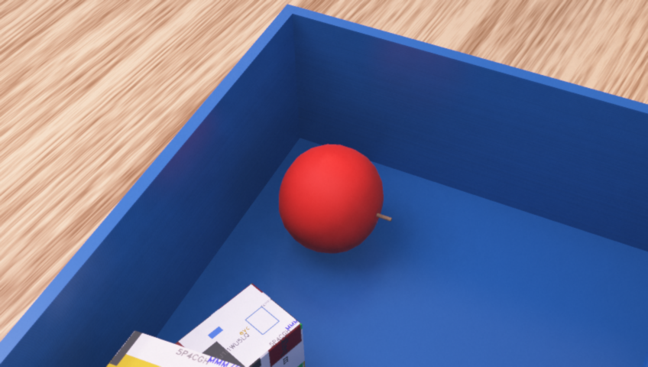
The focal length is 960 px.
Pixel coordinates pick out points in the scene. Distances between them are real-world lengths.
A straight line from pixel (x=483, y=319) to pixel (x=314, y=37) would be 22 cm long.
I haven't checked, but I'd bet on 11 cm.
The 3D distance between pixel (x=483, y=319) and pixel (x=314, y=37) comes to 22 cm.
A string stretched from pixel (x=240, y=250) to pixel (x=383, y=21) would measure 28.1 cm.
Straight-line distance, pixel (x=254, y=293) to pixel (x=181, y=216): 6.9 cm.
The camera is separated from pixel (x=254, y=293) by 56.8 cm.
